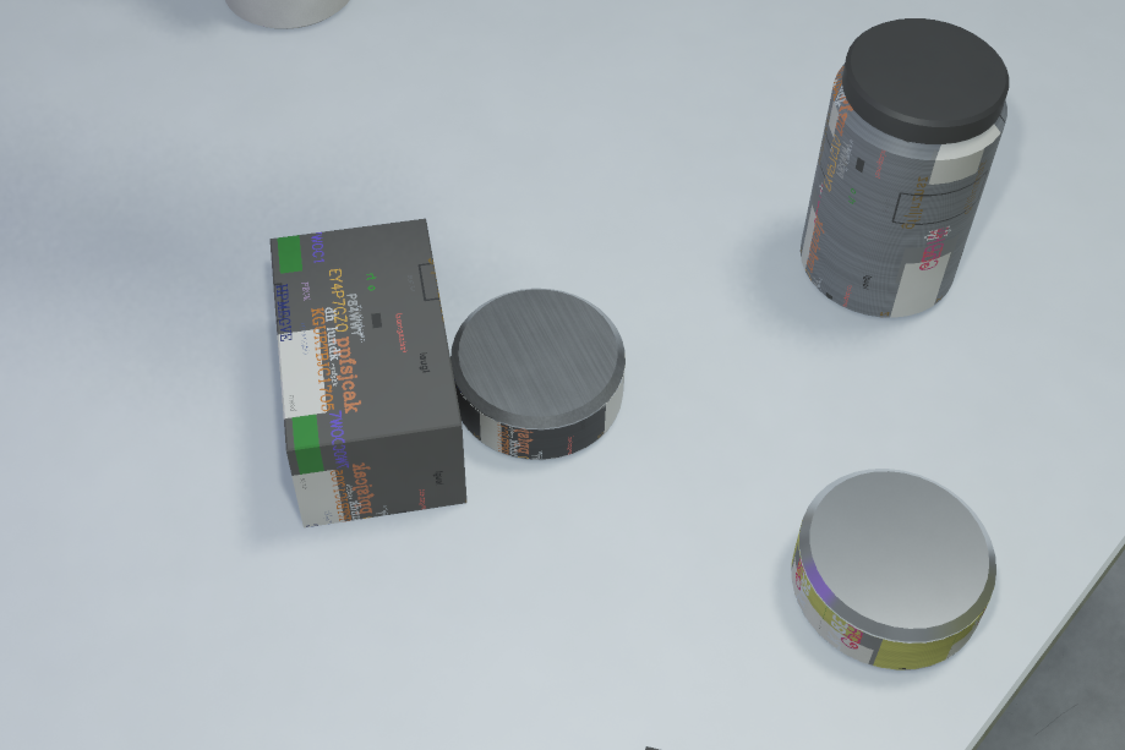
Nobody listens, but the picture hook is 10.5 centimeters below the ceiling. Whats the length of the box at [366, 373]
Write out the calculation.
Depth ≈ 70.3 cm
Opposite edges: (344, 229), (385, 514)
Size in pixels = √((385 − 344)² + (514 − 229)²) = 288 px
Focal length ≈ 1480 px
Actual size = depth × size in pixels ÷ focal length = 70.3 × 288 ÷ 1480 = 13.7 cm
